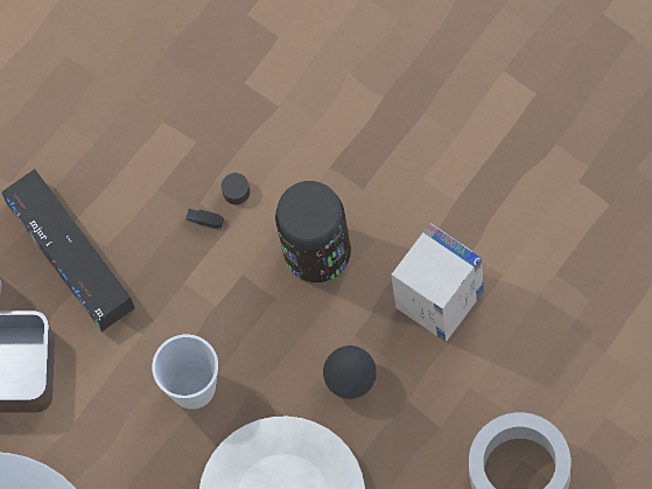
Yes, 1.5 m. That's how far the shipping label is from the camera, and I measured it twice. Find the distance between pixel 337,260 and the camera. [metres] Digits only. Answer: 3.63
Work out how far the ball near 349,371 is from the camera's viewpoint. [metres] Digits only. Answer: 3.59
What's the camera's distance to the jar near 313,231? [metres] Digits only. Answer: 3.55
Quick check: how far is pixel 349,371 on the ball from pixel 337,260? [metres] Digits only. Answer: 0.13
